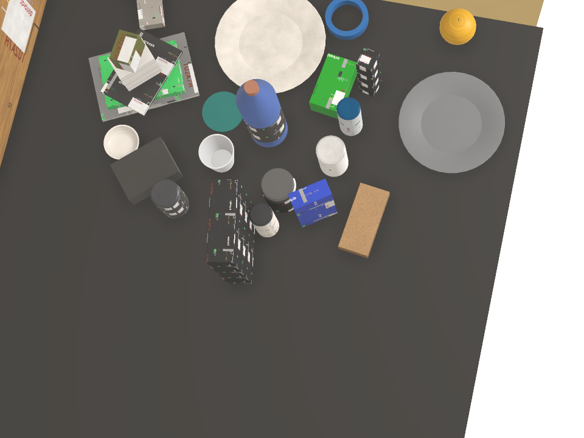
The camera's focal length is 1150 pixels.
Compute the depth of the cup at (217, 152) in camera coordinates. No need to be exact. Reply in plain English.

The cup at (217, 152) sits 2.7 metres from the camera.

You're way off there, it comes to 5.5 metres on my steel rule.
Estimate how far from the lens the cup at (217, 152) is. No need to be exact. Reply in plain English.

The cup at (217, 152) is at a depth of 5.5 metres.

